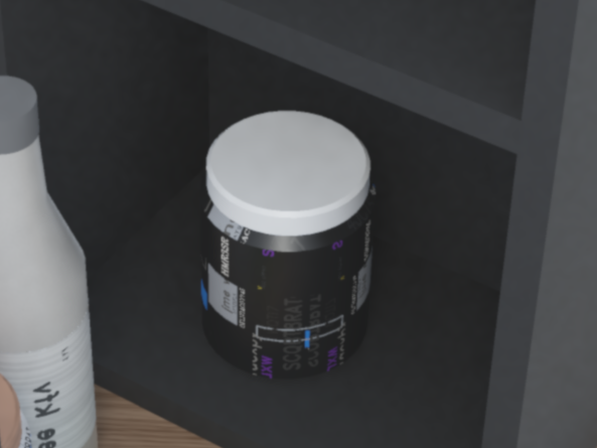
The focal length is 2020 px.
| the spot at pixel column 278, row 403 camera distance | 989 mm |
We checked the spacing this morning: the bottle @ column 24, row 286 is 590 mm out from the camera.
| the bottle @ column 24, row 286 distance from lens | 590 mm |
